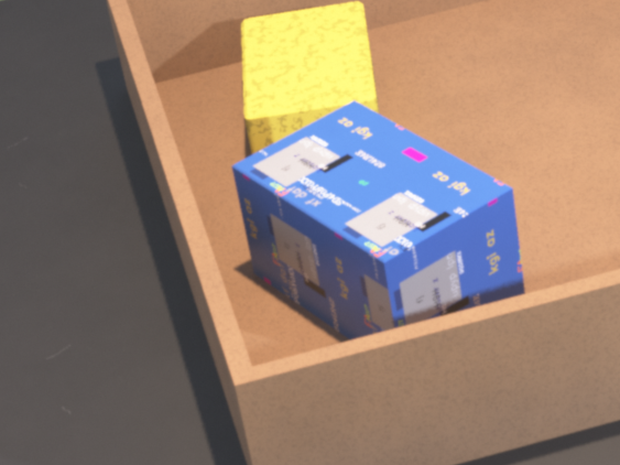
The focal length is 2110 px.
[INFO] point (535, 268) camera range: 1042 millimeters
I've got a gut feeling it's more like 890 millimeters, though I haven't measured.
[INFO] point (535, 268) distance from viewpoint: 1042 millimeters
